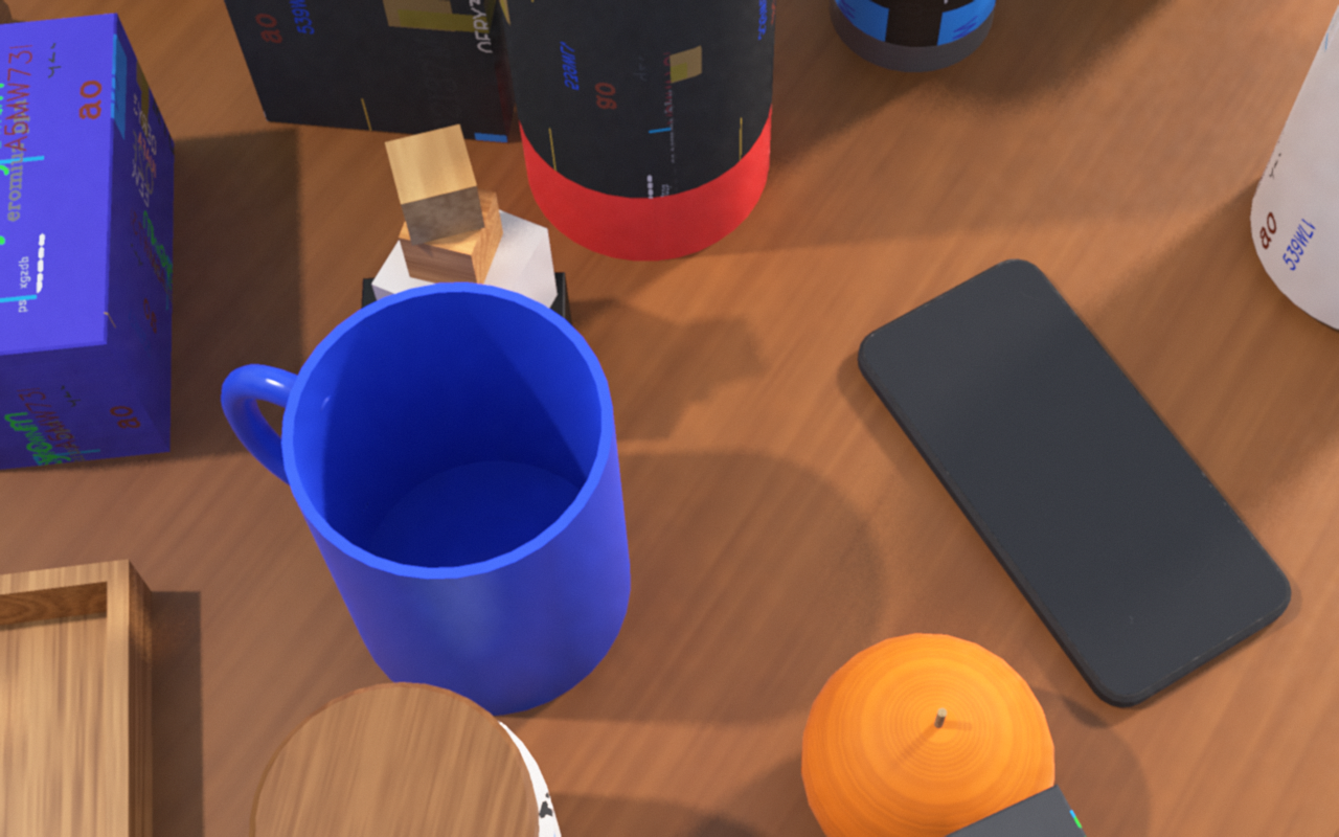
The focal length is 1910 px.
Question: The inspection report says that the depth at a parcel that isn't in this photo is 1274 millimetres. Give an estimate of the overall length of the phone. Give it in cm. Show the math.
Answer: Depth ~ 62.2 cm
Endpoints: (942, 294), (1209, 660)
Span in the image = sqrt((1209 - 942)**2 + (660 - 294)**2) = 453 px
Real span = depth * span in the image / focal length = 62.2 * 453 / 1910 = 14.8 cm
